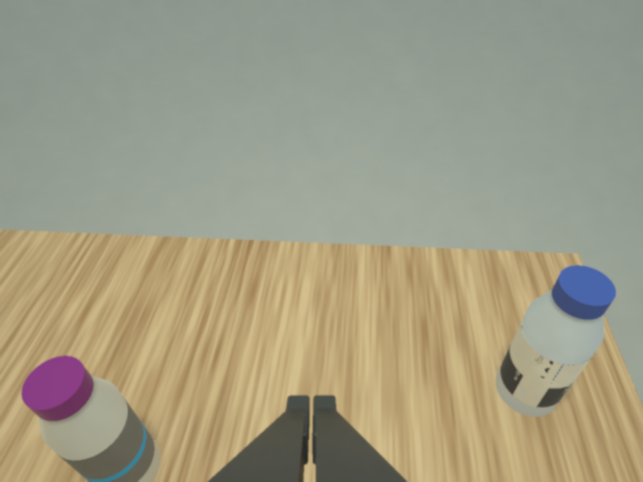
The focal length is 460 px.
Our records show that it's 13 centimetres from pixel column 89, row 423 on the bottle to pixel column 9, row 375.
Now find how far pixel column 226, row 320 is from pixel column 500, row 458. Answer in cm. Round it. 17 centimetres
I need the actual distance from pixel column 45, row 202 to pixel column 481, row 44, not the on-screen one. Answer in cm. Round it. 154 centimetres
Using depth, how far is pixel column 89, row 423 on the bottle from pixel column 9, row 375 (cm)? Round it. 13 centimetres
